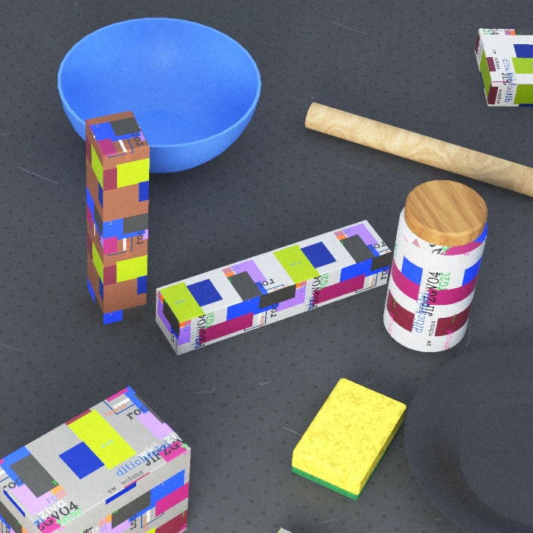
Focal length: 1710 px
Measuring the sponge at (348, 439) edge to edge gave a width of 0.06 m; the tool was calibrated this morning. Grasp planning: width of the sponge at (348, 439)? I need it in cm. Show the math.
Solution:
Physical span = 6.0 cm (given)
Answer: 6.0 cm
